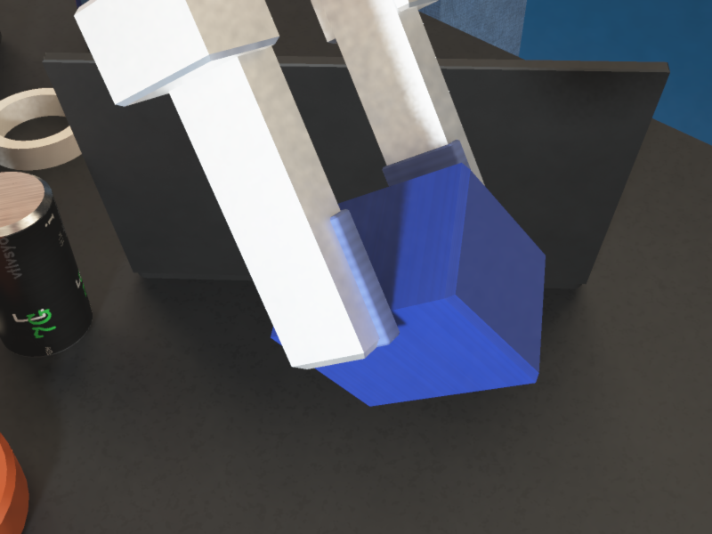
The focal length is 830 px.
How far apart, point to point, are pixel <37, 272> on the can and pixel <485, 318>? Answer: 44 centimeters
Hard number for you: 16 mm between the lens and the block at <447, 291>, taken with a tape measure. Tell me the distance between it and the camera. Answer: That 16 mm doesn't fit this picture. I'd estimate 16 centimeters.
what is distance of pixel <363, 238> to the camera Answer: 19 centimeters
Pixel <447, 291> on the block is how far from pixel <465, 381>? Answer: 4 centimeters
